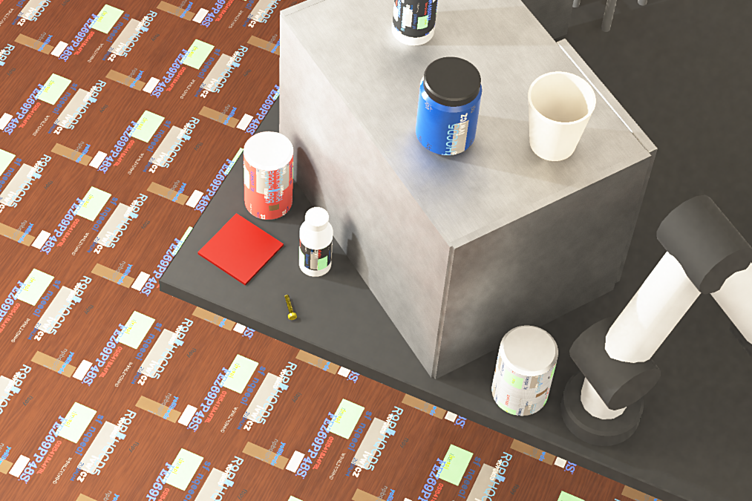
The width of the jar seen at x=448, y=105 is 0.07m.
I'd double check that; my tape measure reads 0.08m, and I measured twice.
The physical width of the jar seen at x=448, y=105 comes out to 0.08m.
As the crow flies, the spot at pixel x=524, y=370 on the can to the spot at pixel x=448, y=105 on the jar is 0.4m.
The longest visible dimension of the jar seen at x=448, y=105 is 0.13m.
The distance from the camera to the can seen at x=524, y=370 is 2.43m.
